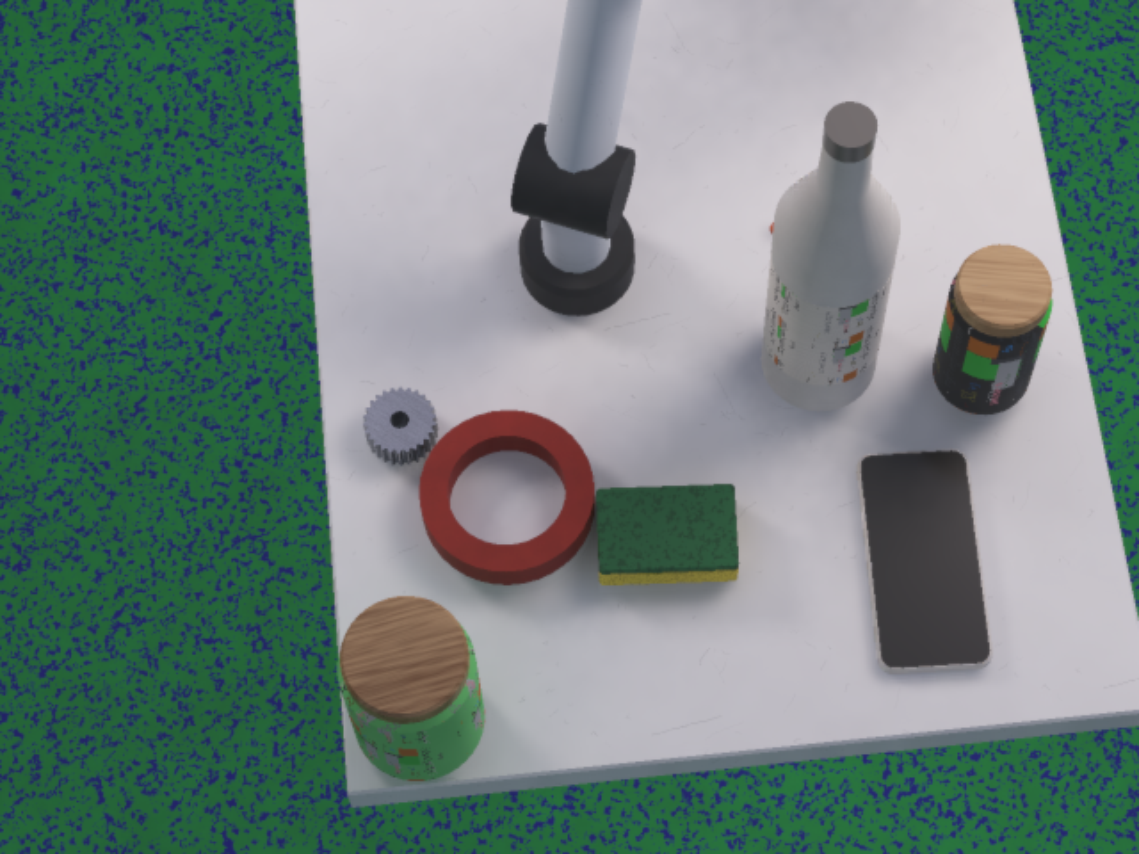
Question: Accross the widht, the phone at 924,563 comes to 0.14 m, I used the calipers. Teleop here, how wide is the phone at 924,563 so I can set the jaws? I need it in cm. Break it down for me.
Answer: True size ≈ 14.0 cm, as given
Answer: 14.0 cm
